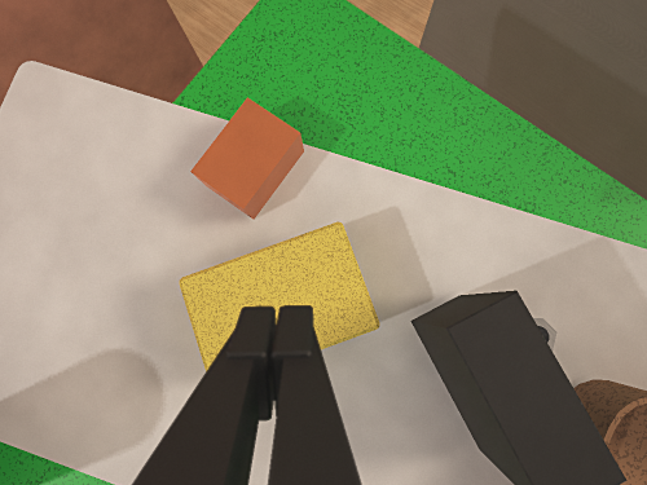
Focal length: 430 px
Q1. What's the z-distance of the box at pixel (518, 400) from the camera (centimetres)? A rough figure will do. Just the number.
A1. 17

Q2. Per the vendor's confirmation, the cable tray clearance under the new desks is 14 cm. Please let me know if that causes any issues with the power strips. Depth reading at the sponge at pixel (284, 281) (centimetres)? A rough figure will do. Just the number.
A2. 23

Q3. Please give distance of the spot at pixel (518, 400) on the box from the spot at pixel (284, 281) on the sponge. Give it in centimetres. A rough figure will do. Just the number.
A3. 12

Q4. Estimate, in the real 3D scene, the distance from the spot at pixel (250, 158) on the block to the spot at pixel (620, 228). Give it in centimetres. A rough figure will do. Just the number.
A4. 24

